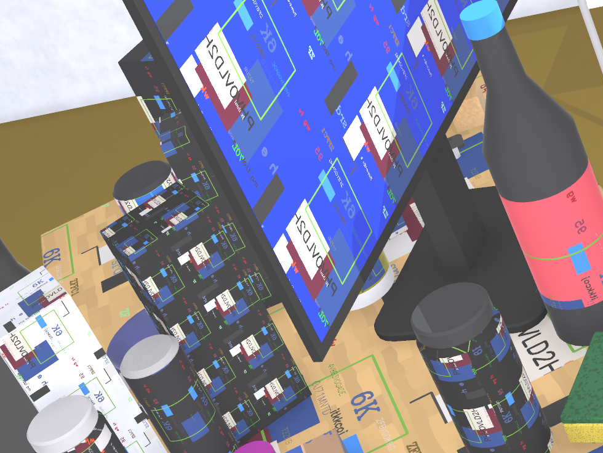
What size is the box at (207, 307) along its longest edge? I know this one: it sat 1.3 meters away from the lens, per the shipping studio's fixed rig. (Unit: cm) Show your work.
Distance from the camera = 130.0 cm (given)
Opposite edges: (145, 202), (274, 420)
Size in pixels = sqrt((274 - 145)^2 + (420 - 202)^2) = 253 px
Focal length: about 1510 px
Actual size = distance from the camera * size in pixels / focal length = 130.0 * 253 / 1510 = 21.8 cm
